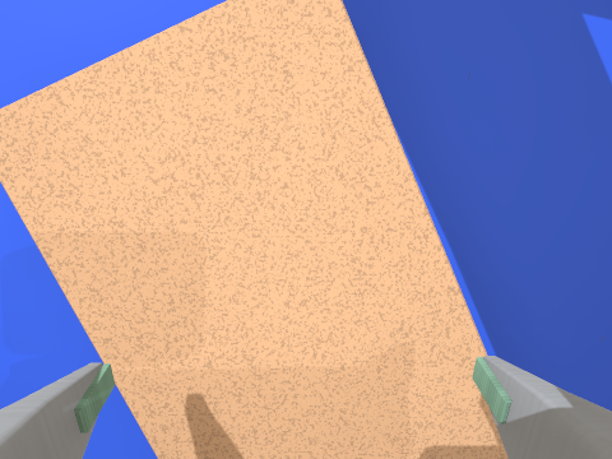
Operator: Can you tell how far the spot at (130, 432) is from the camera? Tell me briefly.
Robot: Roughly 17.6 centimetres.
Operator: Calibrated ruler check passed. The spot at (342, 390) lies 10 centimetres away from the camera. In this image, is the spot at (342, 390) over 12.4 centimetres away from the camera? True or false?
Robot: false
